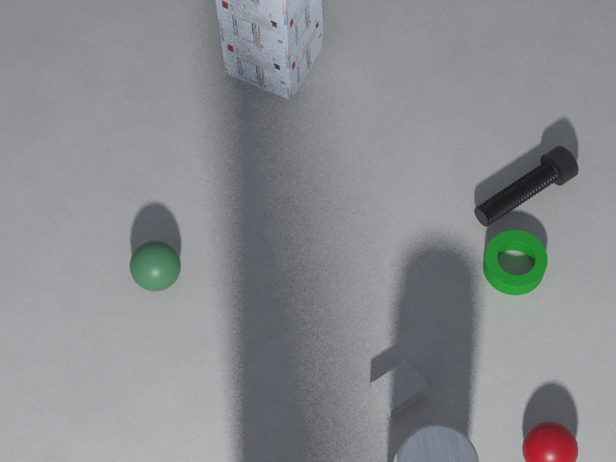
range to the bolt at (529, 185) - 109 centimetres.
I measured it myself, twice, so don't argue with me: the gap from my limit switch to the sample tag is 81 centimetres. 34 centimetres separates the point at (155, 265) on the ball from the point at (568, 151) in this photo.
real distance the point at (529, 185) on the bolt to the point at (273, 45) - 23 centimetres.
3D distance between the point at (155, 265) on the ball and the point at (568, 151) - 34 centimetres.
